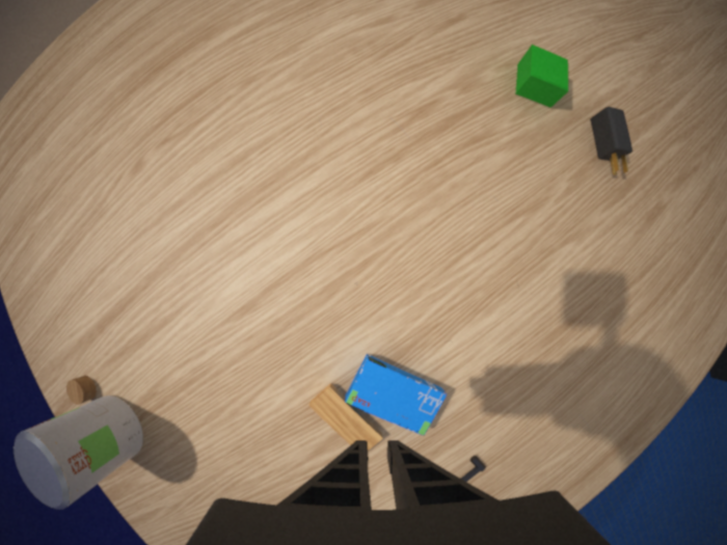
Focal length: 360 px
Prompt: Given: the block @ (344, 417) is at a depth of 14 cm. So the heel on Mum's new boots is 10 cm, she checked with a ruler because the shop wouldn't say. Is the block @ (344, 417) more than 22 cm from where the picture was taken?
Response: no

